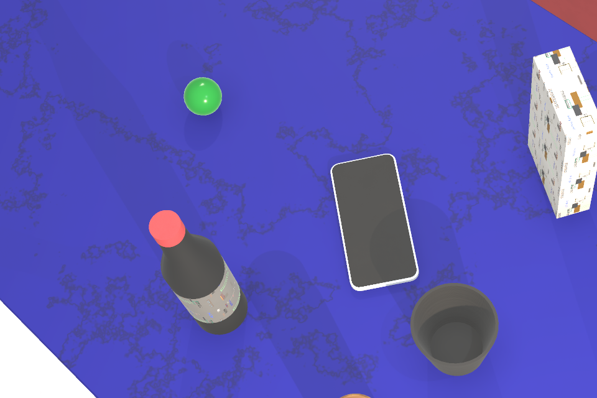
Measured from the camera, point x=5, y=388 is 2193 mm away.
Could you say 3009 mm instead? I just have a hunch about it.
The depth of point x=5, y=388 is 2193 mm.
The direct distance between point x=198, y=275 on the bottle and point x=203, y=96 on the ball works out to 293 mm.
